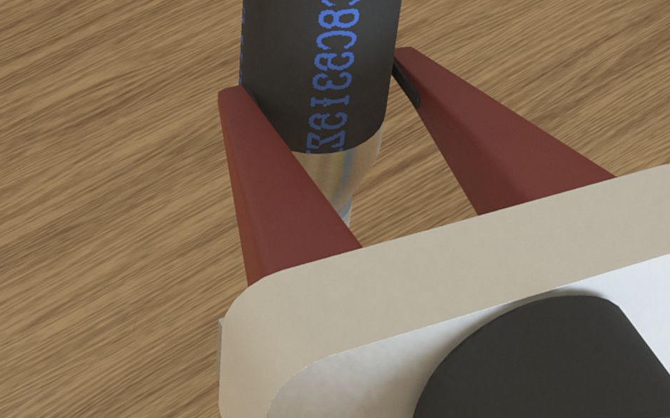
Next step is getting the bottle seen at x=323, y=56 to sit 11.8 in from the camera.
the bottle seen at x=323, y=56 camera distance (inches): 16
